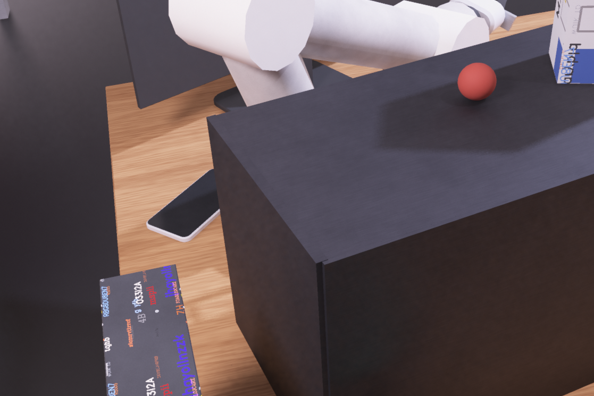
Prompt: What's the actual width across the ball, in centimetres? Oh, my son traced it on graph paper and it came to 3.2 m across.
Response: I think there's been a mix-up: it looks like 3.2 cm, not 3.2 m.

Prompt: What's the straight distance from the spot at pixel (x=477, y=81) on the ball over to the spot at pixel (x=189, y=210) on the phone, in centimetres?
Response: 47.2 cm

